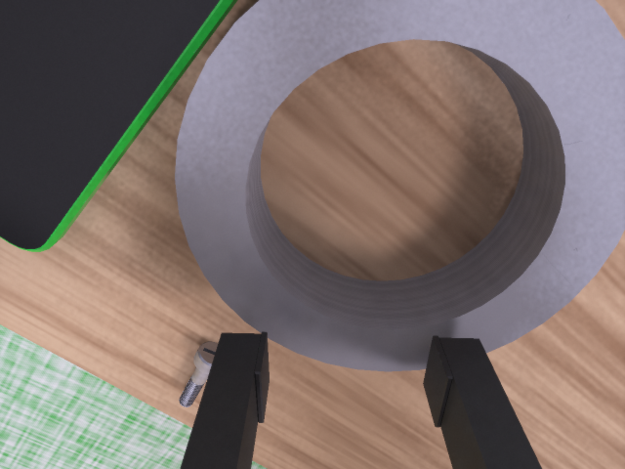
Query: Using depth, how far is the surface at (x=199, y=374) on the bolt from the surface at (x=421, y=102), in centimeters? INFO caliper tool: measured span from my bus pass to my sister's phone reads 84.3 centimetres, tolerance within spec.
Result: 12.1 centimetres
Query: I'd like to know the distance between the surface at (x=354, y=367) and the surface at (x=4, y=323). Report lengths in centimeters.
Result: 13.5 centimetres
